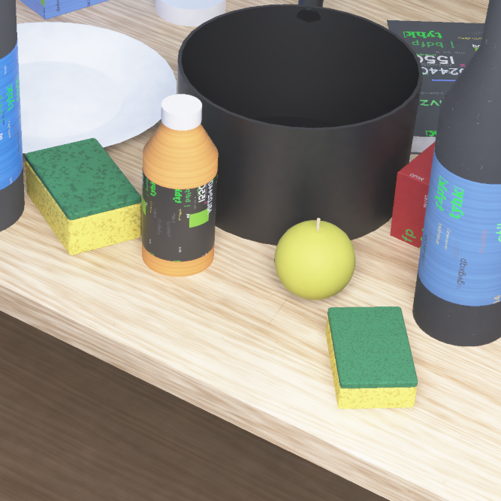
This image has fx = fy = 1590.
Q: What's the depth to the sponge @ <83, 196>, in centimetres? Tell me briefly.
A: Its depth is about 124.8 cm.
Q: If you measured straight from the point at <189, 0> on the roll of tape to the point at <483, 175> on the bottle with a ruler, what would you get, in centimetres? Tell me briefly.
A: It's about 55.2 cm.
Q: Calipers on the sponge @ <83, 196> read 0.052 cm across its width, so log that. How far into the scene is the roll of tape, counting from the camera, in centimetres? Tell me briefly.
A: 156.7 cm or so.
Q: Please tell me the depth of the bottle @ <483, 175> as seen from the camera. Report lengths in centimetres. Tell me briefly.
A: It's roughly 111.6 cm from the lens.
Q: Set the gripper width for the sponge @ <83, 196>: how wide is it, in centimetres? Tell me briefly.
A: About 8.2 cm, going by the photo. Is 0.052 cm a typo?
